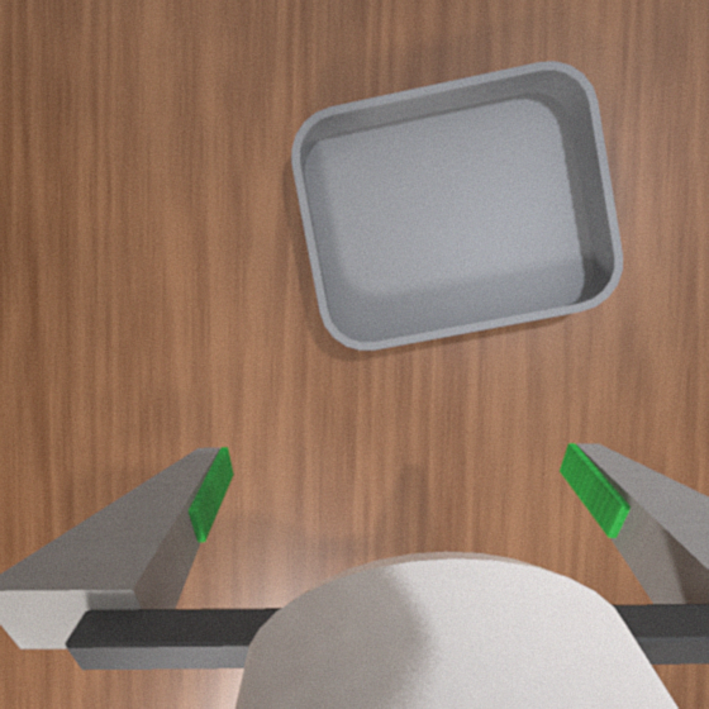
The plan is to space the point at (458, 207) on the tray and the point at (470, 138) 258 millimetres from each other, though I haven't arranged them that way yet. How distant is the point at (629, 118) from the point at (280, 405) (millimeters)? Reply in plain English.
About 242 millimeters apart.

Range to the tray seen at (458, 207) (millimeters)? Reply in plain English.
Around 181 millimeters.

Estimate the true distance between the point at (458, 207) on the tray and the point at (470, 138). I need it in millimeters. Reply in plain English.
Somewhere around 36 millimeters.

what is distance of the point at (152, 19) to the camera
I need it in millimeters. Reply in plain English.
Approximately 185 millimeters.

